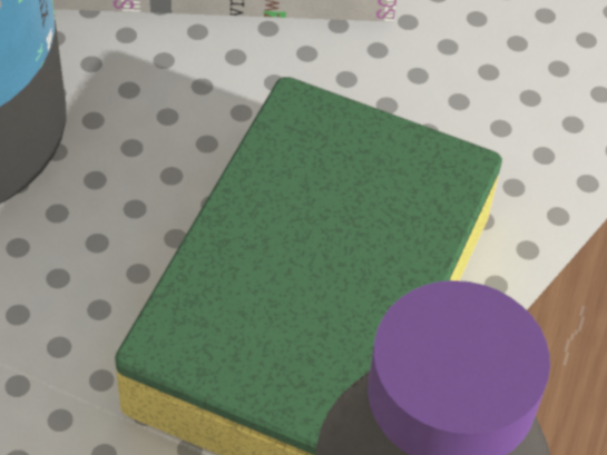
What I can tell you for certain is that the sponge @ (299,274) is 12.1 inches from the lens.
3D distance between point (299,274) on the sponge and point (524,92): 3.5 inches
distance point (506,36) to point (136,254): 4.3 inches
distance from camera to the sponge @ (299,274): 12.1 inches
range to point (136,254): 13.2 inches
